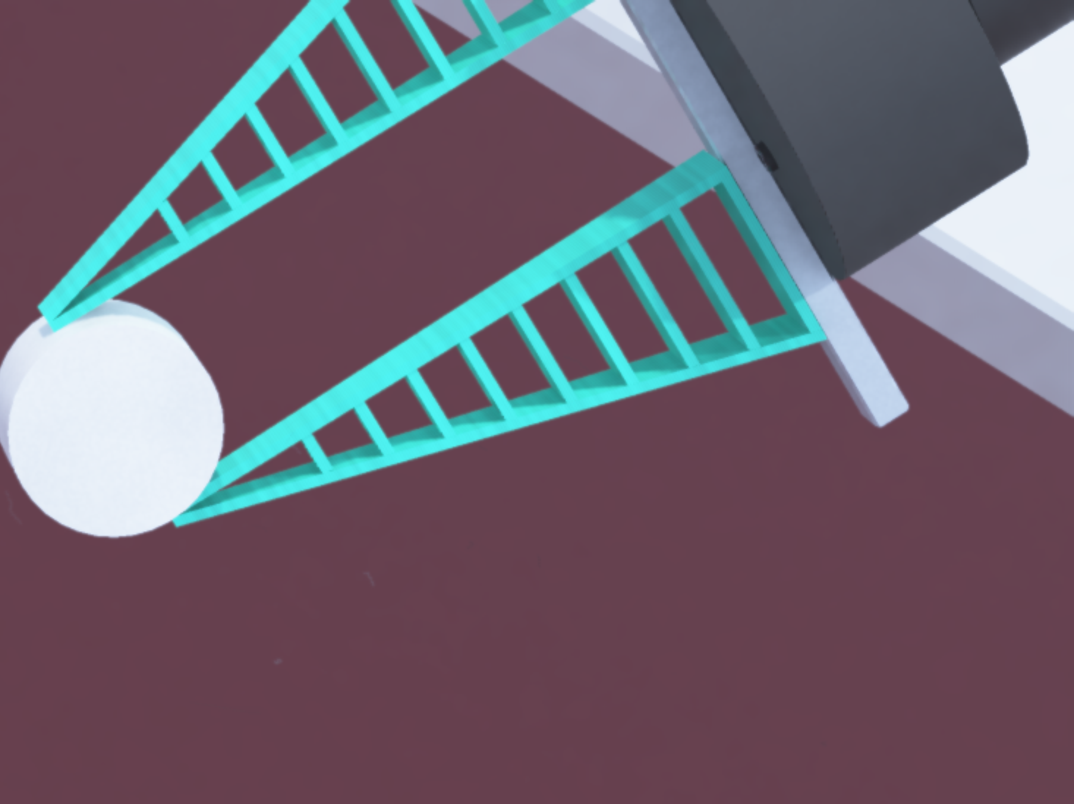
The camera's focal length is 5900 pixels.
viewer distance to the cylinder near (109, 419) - 87.9 centimetres
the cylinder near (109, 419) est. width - 3.2 centimetres
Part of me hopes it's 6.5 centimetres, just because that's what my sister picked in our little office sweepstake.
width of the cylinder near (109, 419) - 3.2 centimetres
